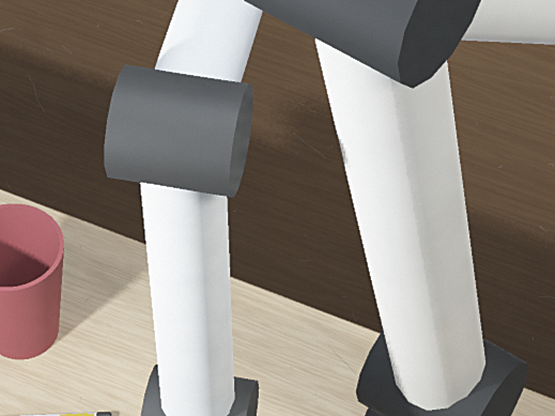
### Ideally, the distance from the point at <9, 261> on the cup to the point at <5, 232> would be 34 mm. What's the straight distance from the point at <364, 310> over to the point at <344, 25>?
1171 mm

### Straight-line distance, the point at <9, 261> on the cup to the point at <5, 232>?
29 mm

